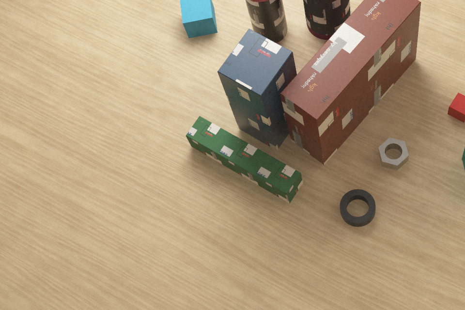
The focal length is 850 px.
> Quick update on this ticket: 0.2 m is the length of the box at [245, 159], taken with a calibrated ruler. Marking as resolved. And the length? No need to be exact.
0.2 m.
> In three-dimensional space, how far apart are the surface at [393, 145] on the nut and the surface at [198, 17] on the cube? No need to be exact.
0.4 m.
